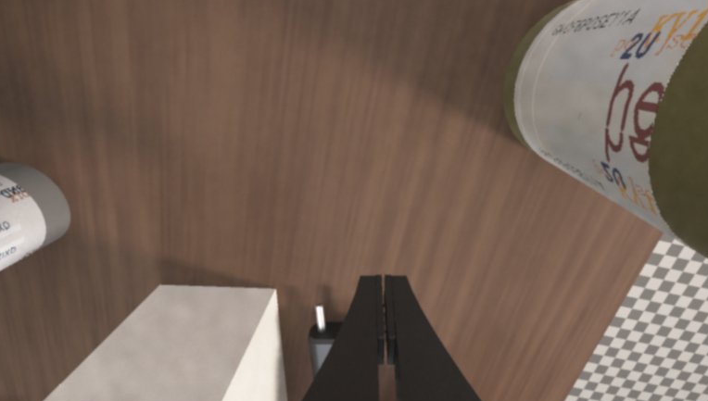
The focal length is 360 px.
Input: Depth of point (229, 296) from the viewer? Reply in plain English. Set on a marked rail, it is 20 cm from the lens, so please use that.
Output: The camera is separated from point (229, 296) by 20 cm.
